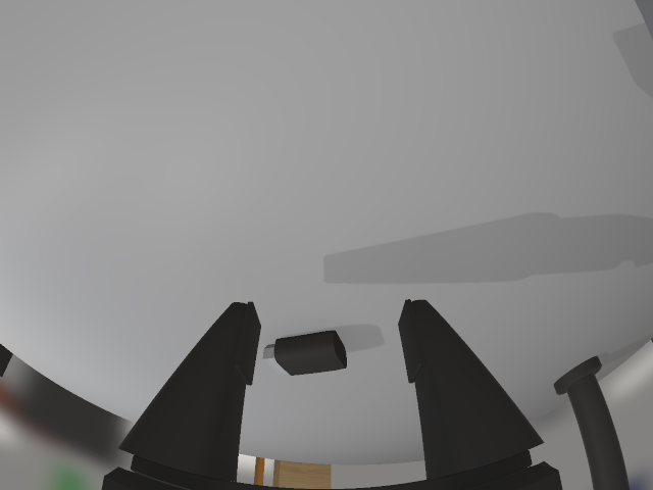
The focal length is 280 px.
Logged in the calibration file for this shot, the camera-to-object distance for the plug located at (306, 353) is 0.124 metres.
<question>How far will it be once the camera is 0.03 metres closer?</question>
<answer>0.094 metres</answer>
